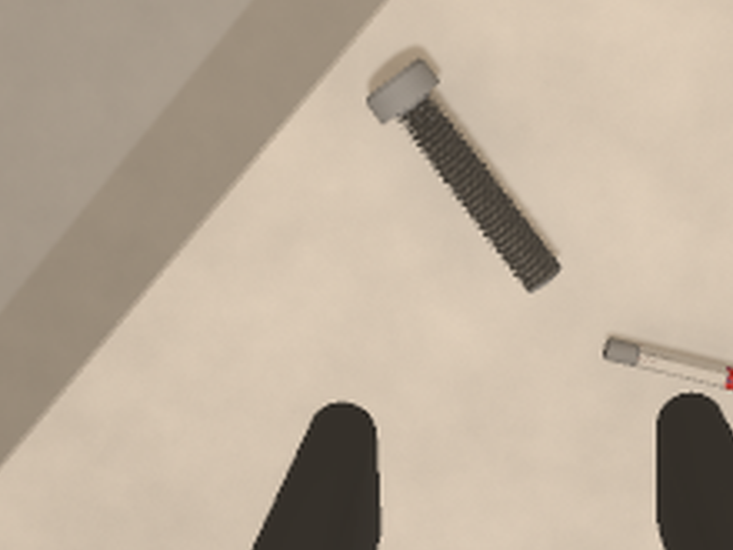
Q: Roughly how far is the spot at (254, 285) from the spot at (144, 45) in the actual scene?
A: roughly 0.776 m
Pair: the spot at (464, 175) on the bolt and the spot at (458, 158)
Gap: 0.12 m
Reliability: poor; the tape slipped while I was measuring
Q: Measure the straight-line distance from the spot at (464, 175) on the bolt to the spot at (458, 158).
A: roughly 0.008 m
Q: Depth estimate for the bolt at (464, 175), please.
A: roughly 0.433 m
